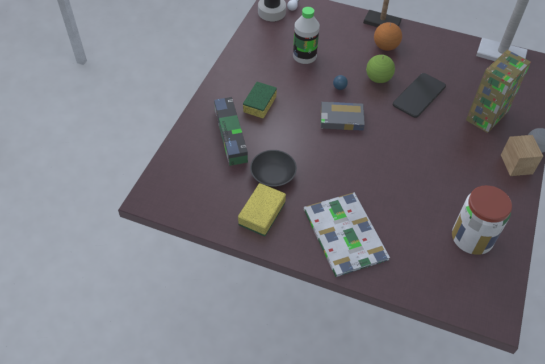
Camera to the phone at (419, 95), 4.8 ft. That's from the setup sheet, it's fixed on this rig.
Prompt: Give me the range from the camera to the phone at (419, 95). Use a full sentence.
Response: The depth of the phone at (419, 95) is 4.8 ft.

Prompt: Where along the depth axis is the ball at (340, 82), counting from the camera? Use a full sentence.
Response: The camera depth at the ball at (340, 82) is 4.8 ft.

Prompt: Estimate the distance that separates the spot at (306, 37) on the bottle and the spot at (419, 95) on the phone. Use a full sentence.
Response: Measured in 3D, the distance from the spot at (306, 37) on the bottle to the spot at (419, 95) on the phone is 1 ft.

